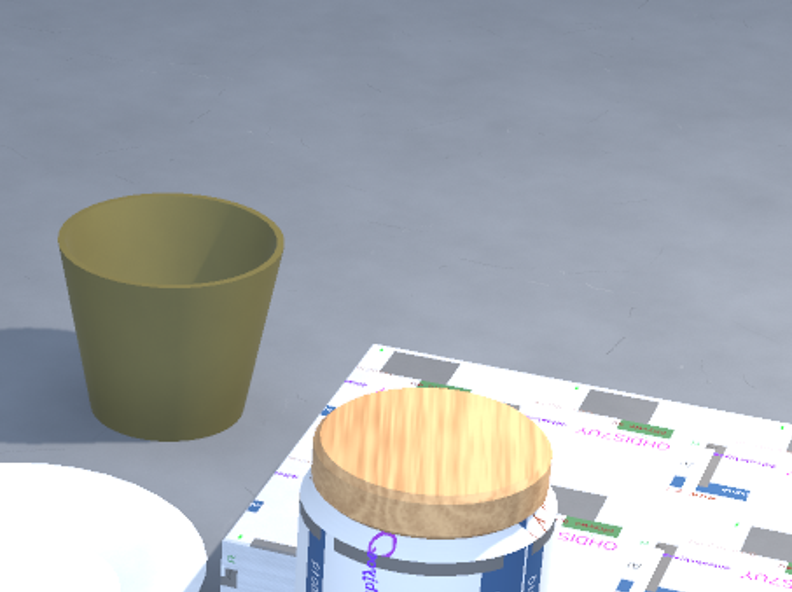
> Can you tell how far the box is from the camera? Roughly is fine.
The box has a depth from the camera of 95 centimetres.
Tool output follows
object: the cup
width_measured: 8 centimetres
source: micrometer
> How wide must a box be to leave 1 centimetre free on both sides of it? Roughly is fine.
Going by the figure you gave, it's 10 centimetres.
